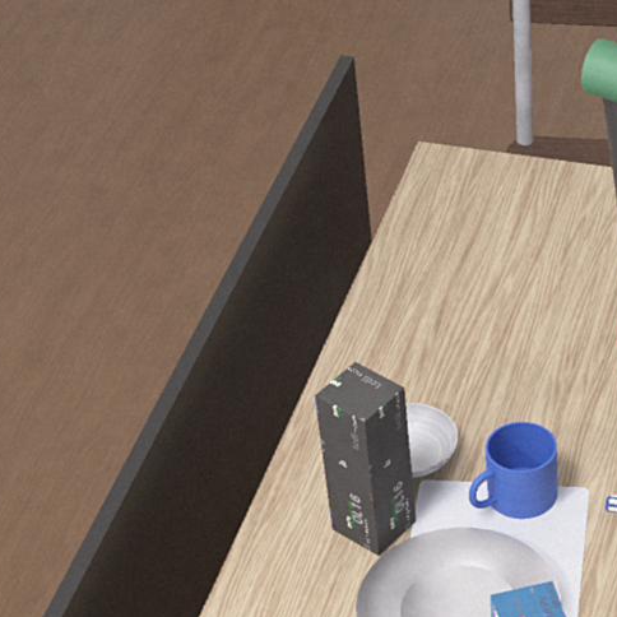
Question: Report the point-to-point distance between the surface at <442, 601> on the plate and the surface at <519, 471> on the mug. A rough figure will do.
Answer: 0.2 m.

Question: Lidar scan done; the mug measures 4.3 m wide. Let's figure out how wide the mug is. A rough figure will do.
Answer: 4.3 m can't be right. It looks like about 0.1 m.

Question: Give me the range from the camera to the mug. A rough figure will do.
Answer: 2.4 m.

